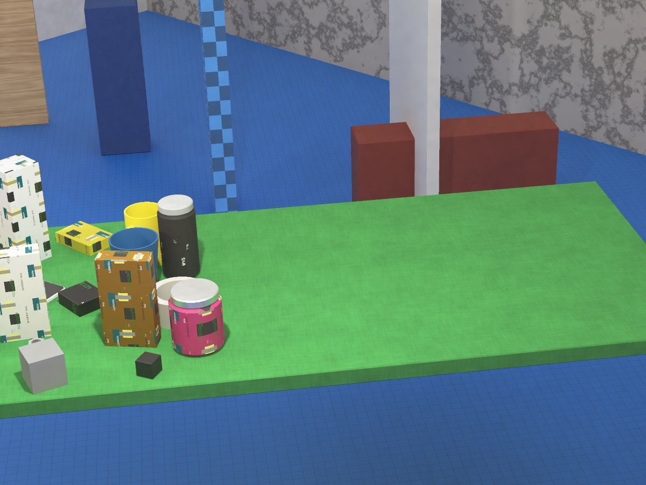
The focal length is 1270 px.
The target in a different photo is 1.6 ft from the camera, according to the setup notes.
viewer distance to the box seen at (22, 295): 7 ft.
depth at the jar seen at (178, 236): 7.5 ft.
